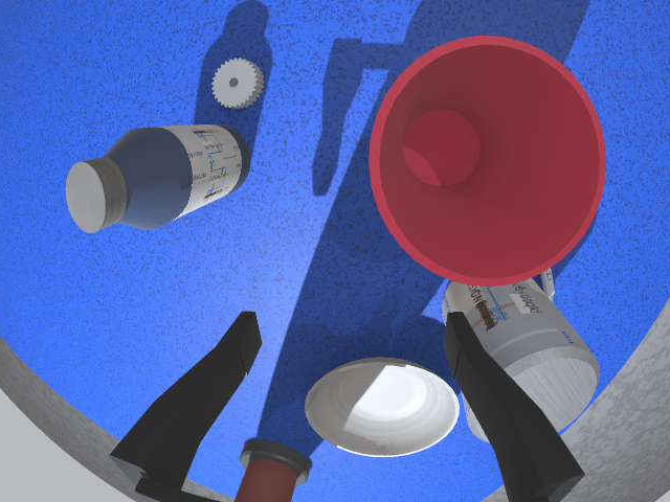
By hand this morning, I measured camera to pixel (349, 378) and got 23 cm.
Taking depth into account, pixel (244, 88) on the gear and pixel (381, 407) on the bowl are 25 cm apart.
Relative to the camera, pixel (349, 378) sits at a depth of 23 cm.
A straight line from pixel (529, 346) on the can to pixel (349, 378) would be 16 cm long.
